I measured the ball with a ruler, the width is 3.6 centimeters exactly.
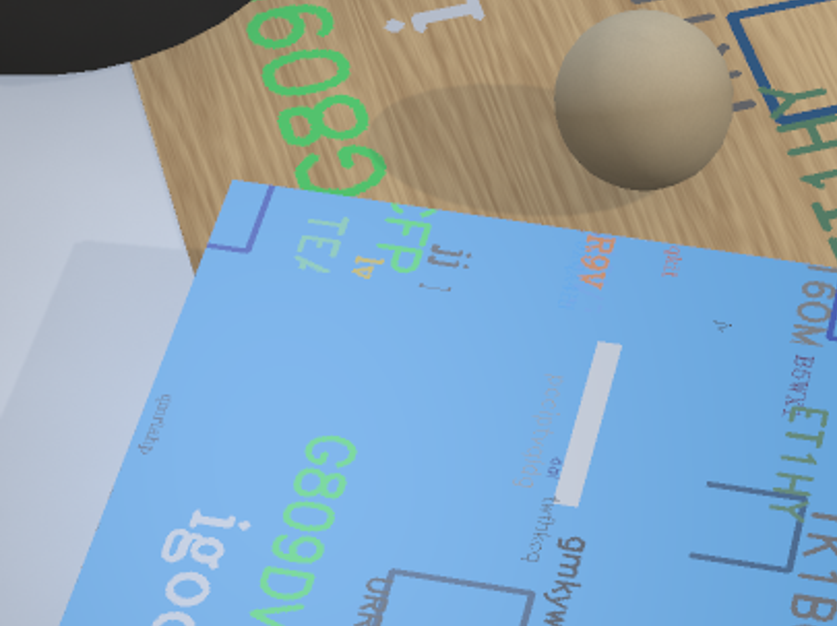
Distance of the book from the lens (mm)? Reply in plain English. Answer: The camera is 618 mm from the book.
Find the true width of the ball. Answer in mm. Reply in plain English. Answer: No need to estimate: it's 36 mm.
